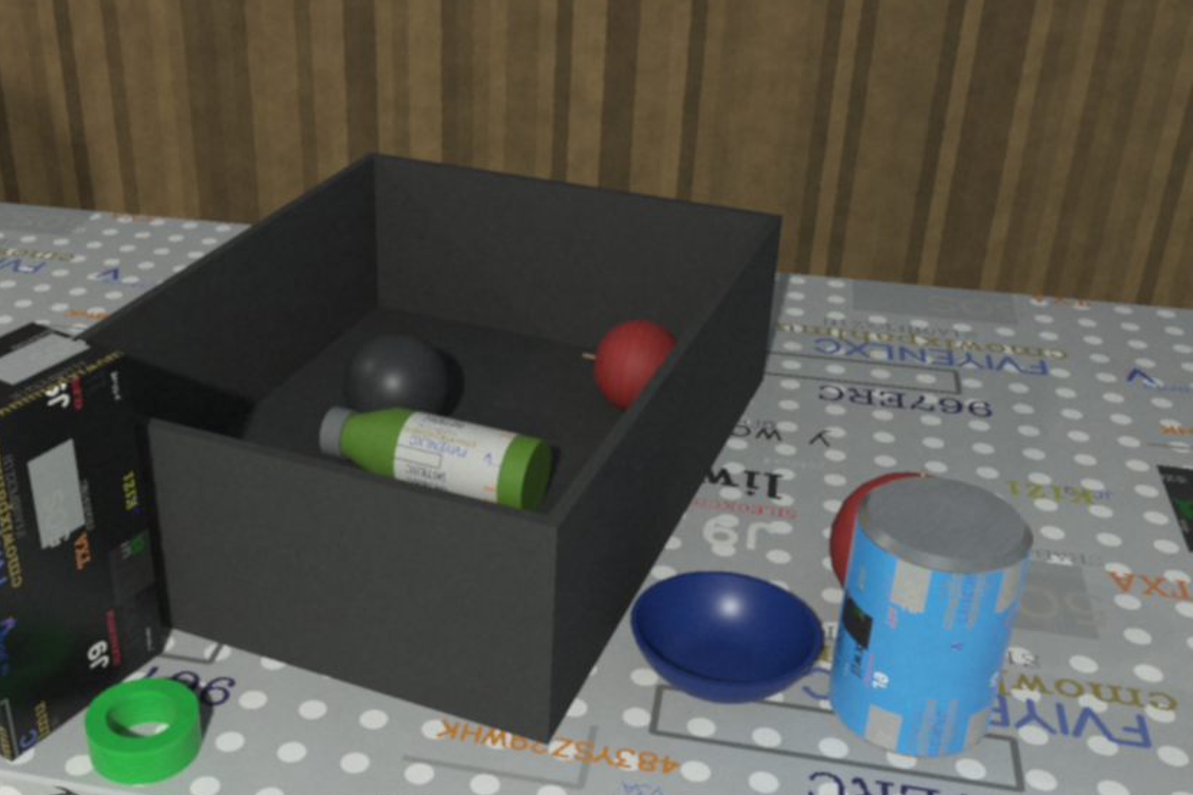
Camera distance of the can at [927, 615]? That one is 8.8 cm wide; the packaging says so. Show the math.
True span = 8.8 cm (your figure)
Edges: (843, 597), (1009, 636)
Apparent span = √((1009 - 843)² + (636 - 597)²) = 171 px
Focal length ≈ 1410 px
Depth = focal length × true span / apparent span = 1410 × 8.8 / 171 = 72.6 cm
